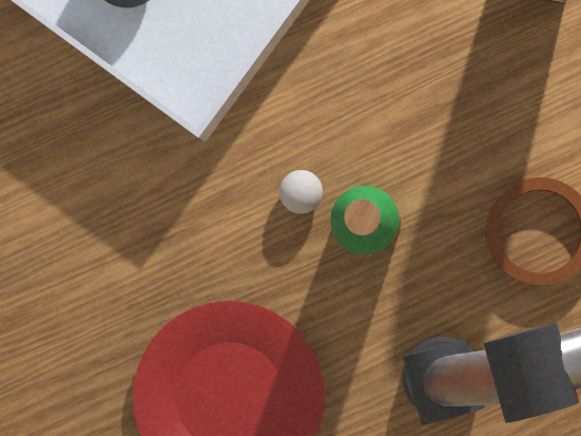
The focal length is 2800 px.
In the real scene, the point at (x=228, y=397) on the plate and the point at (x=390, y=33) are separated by 1.2 ft, point to point.
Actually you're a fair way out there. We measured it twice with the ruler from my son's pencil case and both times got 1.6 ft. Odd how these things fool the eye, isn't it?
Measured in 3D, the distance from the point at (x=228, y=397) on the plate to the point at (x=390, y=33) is 1.6 ft.
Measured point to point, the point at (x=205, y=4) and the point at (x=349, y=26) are 0.6 ft apart.
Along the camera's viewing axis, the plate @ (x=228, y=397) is 11.3 ft out.
